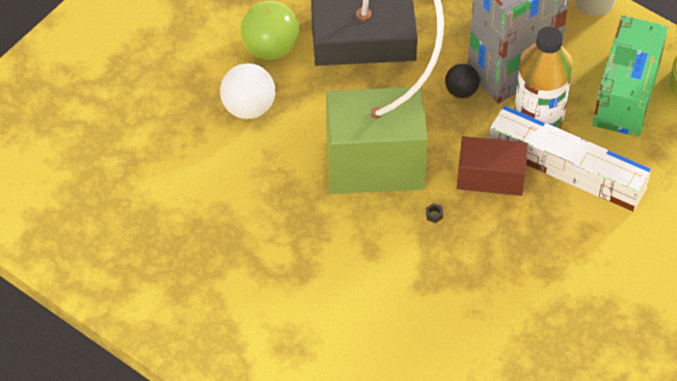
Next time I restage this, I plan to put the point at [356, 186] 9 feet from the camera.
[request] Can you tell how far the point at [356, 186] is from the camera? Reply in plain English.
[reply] Its depth is about 8 feet.
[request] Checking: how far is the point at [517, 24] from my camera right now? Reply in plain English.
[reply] Roughly 8 feet.
